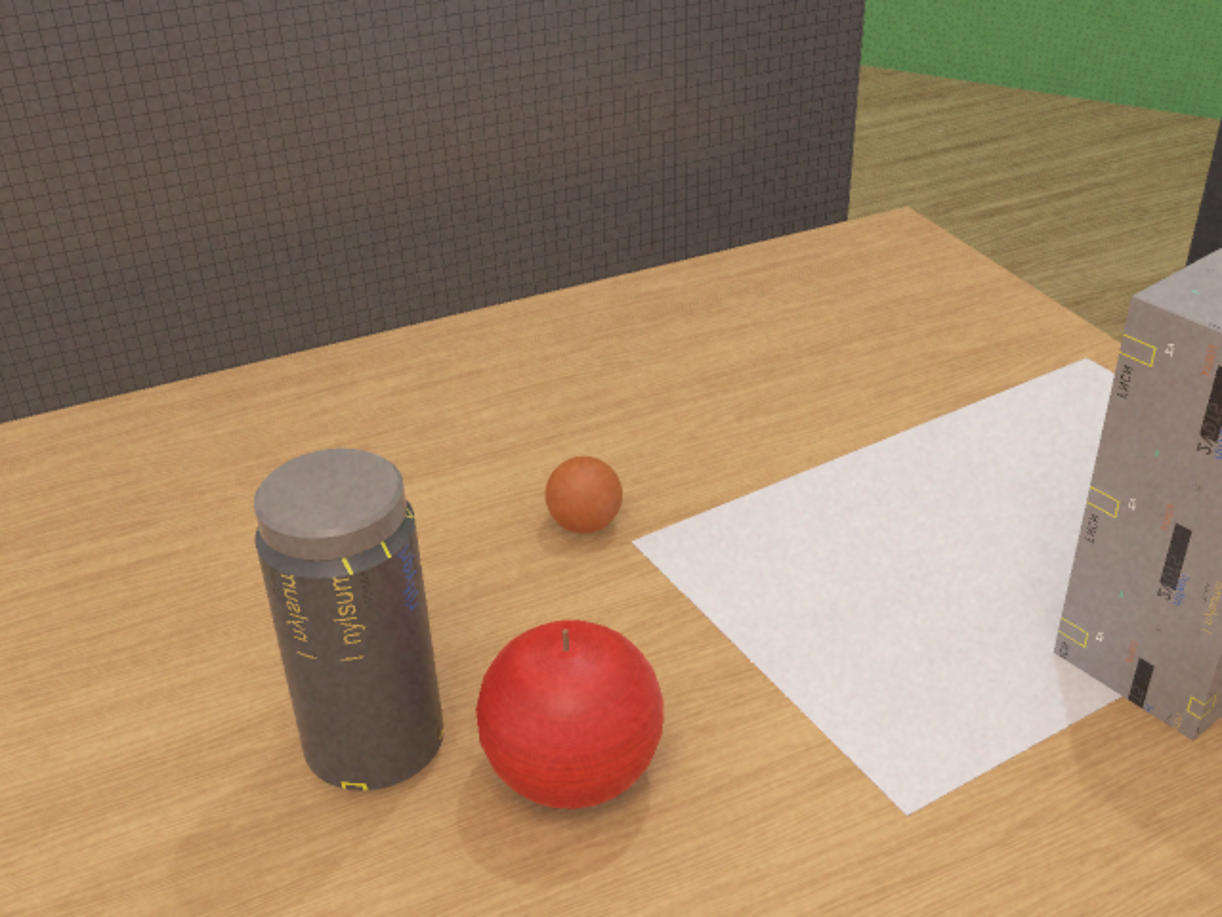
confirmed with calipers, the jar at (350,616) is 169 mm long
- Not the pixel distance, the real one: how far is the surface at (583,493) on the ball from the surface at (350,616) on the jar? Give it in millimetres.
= 230
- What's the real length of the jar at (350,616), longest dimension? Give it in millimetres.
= 169
